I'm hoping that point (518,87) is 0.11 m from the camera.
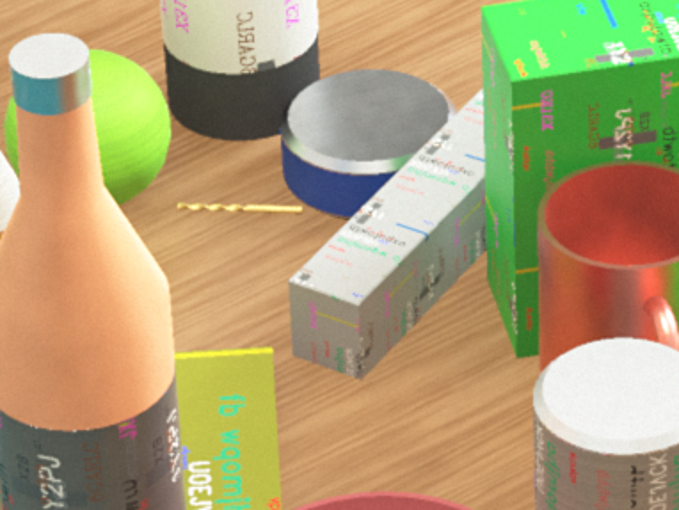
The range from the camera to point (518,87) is 1.83 m.
